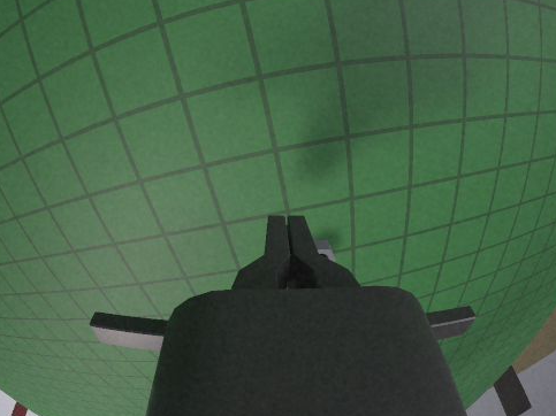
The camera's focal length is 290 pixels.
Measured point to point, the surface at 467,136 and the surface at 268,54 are 11cm apart.
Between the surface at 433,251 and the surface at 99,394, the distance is 42cm.
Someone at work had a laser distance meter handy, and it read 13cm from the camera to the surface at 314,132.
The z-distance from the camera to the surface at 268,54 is 11cm.
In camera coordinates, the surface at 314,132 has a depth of 13cm.
